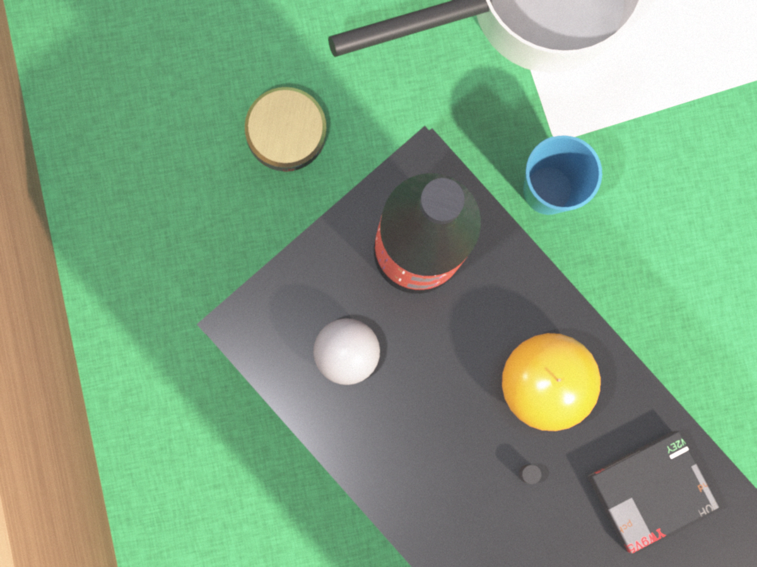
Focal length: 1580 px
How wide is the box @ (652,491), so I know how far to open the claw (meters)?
0.09 m
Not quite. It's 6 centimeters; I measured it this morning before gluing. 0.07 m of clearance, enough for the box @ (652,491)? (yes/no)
yes
